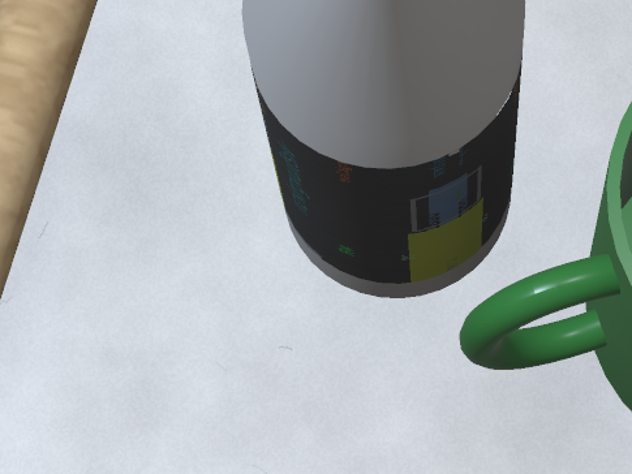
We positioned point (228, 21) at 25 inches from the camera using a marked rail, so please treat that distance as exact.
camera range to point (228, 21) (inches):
25
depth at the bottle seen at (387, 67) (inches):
18.6
